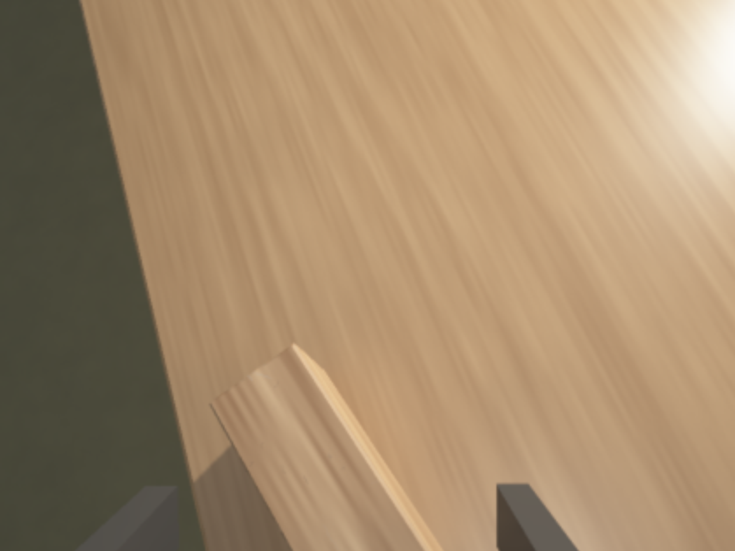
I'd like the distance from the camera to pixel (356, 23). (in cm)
25.1 cm
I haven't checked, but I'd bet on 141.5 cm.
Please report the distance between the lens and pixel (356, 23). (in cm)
25.1 cm
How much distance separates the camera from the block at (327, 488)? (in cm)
14.6 cm
